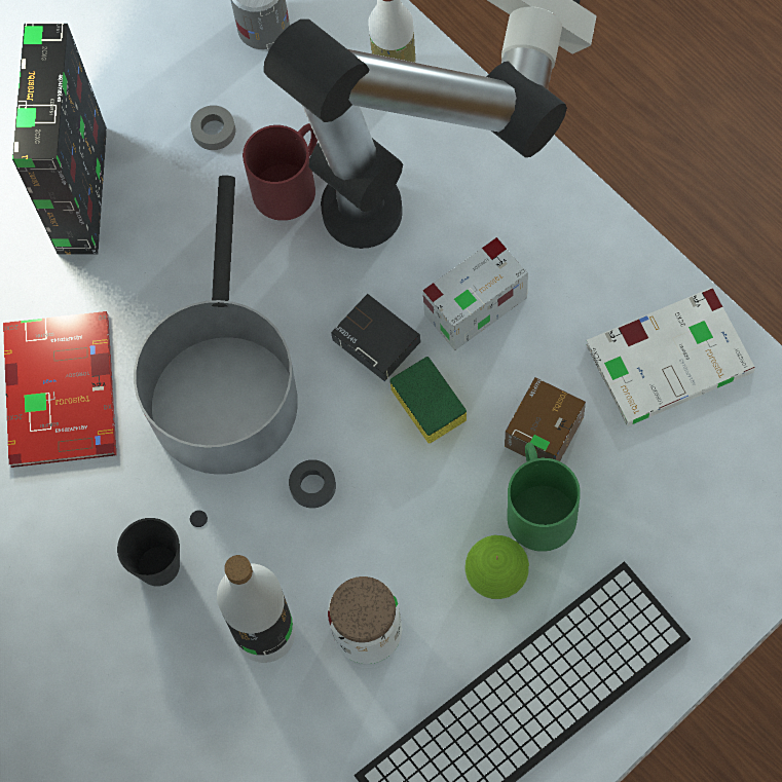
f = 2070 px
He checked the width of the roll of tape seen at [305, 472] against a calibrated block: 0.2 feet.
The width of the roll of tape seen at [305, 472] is 0.2 feet.
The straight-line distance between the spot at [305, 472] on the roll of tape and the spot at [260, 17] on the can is 2.2 feet.
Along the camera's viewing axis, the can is 9.5 feet out.
